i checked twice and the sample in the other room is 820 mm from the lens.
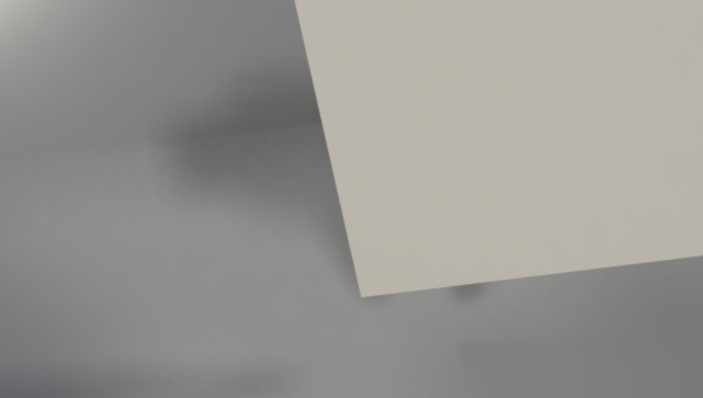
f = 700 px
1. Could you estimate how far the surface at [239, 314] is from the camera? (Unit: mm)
About 93 mm from the camera.
